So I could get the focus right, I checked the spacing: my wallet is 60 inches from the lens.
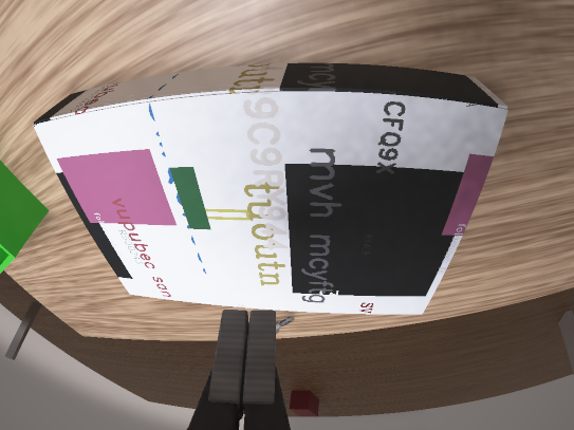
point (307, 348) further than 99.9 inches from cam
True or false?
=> False.
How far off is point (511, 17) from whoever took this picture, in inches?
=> 3.8 inches.
